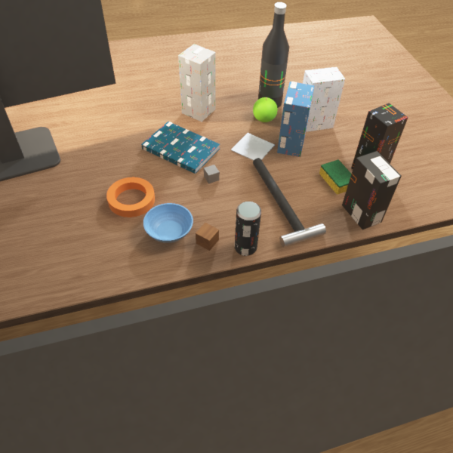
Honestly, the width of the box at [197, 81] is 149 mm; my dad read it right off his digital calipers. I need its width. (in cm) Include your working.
Real span ~ 14.9 cm (given)
There's nothing to calculate: the width is 14.9 cm.
